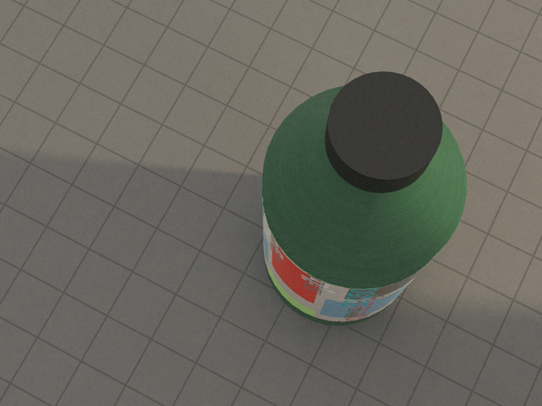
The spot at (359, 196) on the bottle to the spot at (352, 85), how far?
Looks like 3.2 centimetres.
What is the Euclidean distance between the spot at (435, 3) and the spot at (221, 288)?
Around 17.1 centimetres, point to point.
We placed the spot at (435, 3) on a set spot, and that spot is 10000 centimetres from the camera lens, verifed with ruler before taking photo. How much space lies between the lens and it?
That 10000 centimetres doesn't fit this picture. I'd estimate 41.9 centimetres.
